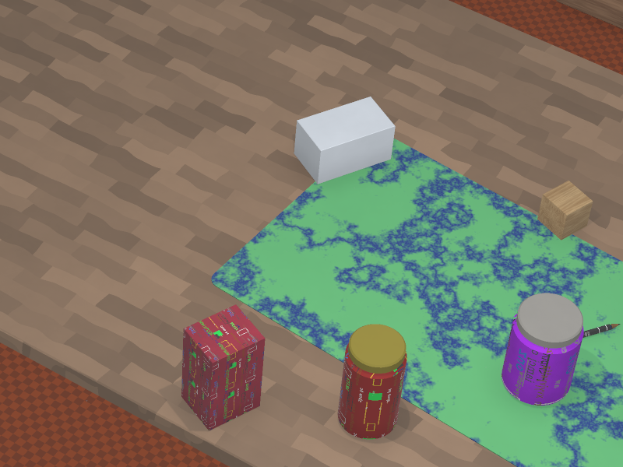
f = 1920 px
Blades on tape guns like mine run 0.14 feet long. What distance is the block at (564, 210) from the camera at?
8.6 feet
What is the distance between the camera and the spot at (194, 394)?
7.8 feet
